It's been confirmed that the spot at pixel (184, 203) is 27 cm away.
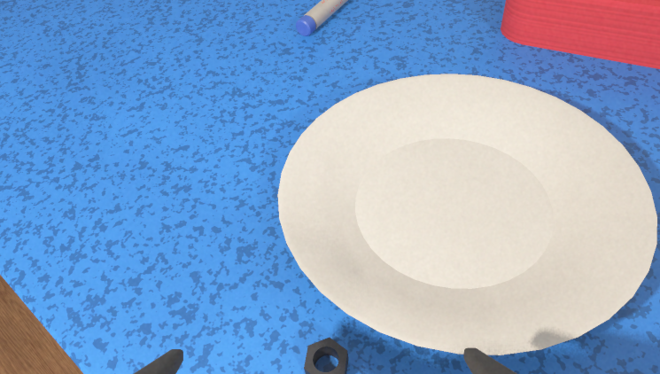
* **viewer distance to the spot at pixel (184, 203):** 27 cm
